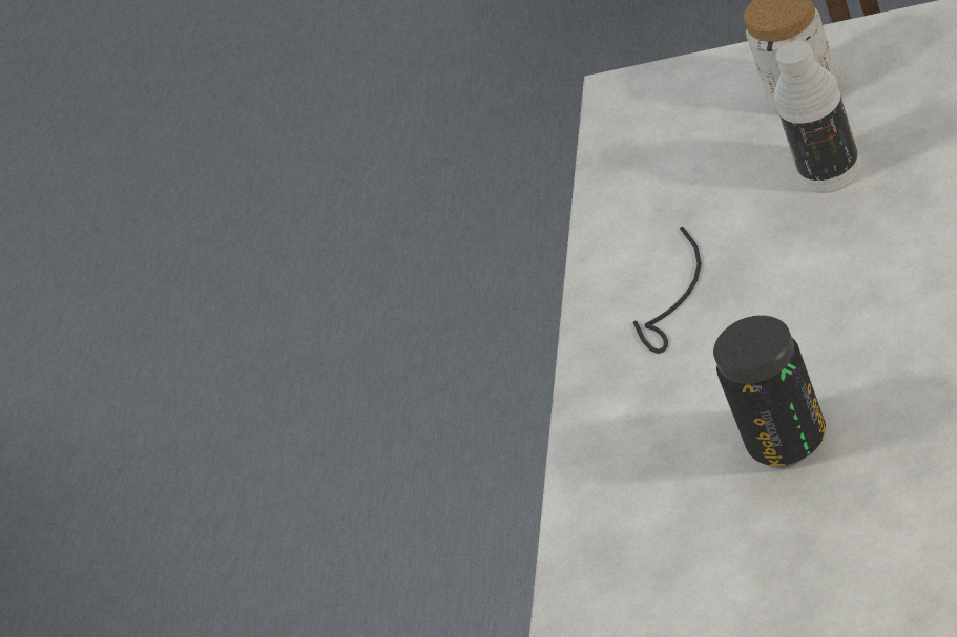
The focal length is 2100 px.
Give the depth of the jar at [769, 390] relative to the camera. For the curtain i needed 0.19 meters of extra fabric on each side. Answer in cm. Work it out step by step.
Actual size: about 6.2 cm
Opposite edges: (729, 404), (808, 376)
Size in the image = sqrt((808 - 729)^2 + (404 - 376)^2) = 84 px
Distance = focal length * actual size / size in the image = 2100 * 6.2 / 84 = 155.0 cm
